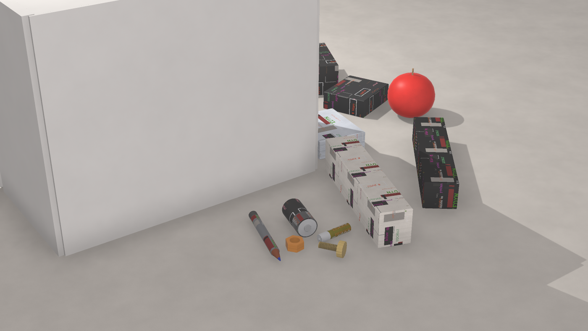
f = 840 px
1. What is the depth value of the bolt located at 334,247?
Around 94.8 centimetres
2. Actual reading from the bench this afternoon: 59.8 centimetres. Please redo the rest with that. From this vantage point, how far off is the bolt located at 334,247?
59.8 centimetres
